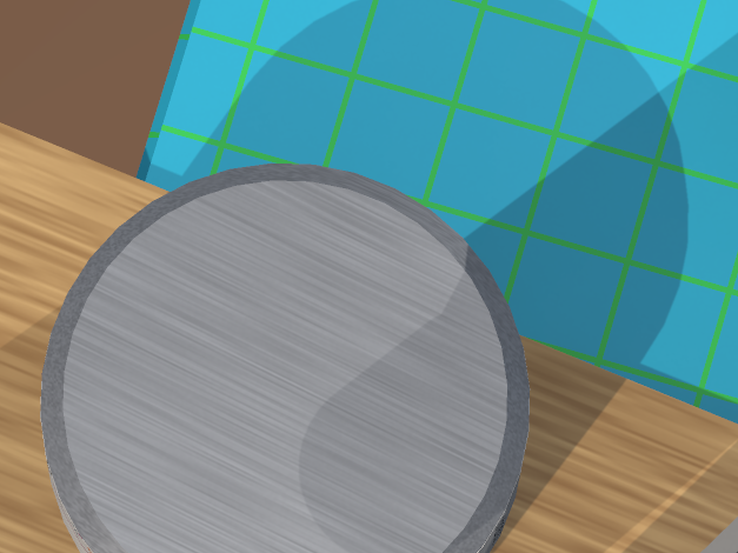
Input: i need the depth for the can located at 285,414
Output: I'd estimate 111.2 centimetres.
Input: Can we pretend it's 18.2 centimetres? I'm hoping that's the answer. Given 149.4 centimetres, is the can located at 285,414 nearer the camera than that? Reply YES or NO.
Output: YES
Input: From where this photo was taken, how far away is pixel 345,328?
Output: Somewhere near 111.5 centimetres.
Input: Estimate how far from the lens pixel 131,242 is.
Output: It's 111.8 centimetres away.
